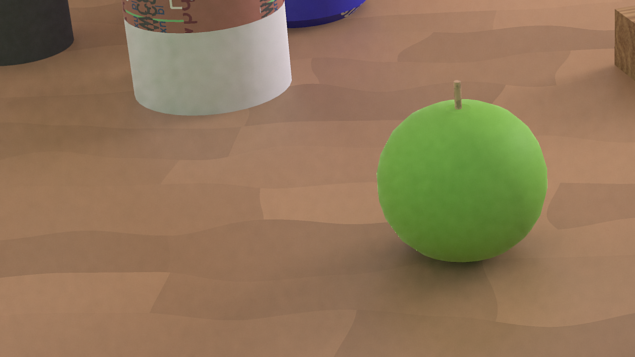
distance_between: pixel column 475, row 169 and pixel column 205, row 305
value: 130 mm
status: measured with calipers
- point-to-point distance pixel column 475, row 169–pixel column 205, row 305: 130 mm.
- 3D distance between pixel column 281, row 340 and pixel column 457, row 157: 105 mm.
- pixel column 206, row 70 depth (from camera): 840 mm.
